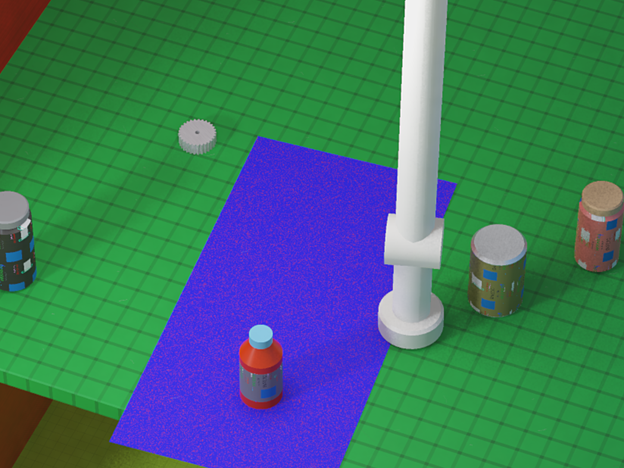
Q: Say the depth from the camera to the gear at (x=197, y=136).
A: 4.23 m
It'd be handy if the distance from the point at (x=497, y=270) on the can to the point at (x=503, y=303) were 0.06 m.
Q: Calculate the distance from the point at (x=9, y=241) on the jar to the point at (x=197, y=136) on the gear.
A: 0.38 m
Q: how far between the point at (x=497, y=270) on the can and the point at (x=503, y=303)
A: 0.07 m
